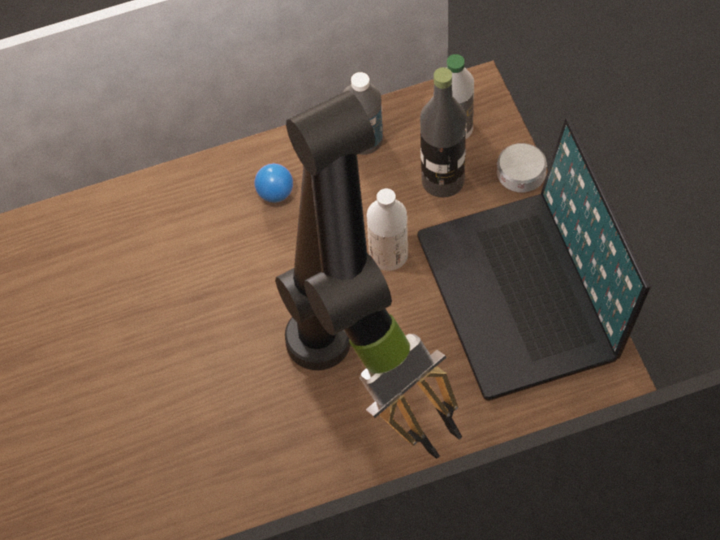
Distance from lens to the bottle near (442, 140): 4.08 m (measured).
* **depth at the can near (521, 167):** 4.24 m.
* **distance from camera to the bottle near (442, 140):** 4.08 m.
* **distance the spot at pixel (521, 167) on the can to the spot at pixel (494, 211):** 0.11 m.
